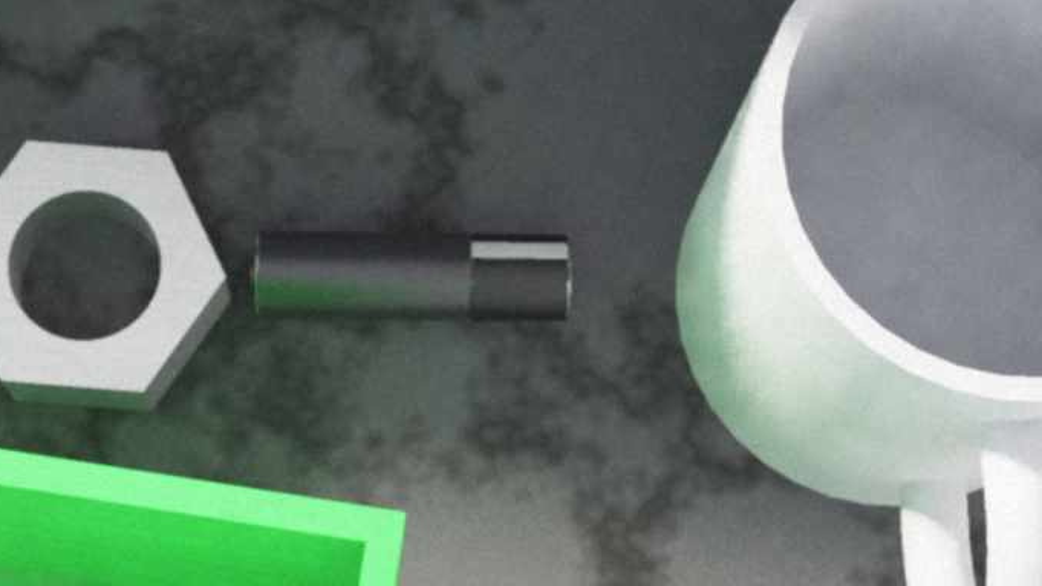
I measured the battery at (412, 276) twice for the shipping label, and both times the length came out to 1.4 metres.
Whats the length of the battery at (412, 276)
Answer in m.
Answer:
I think there's been a mix-up: it looks like 0.051 metres, not 1.4 metres.
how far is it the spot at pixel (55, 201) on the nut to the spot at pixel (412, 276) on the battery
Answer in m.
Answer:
0.058 metres
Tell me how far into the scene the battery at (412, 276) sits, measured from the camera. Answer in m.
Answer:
0.508 metres
